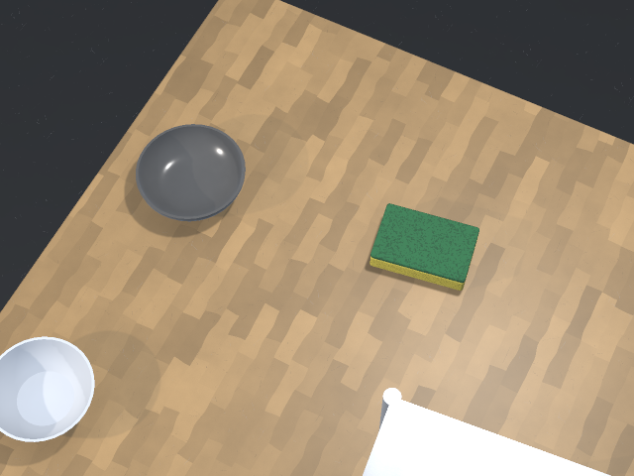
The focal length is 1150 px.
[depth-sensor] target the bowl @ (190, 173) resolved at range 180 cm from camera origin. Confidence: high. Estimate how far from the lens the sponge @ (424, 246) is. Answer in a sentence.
The camera is 170 cm from the sponge @ (424, 246).

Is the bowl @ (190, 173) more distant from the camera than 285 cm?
no

